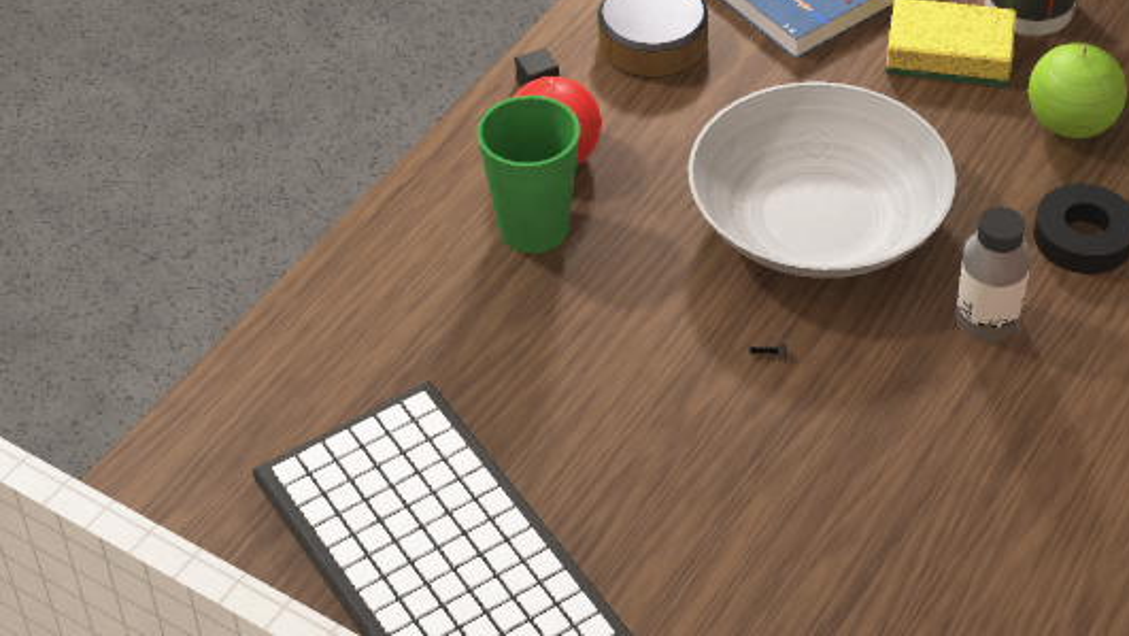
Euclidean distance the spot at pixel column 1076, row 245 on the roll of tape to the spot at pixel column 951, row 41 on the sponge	0.22 metres
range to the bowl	1.63 metres
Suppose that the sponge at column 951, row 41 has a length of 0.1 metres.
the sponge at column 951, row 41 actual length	0.1 metres
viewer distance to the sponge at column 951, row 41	1.84 metres
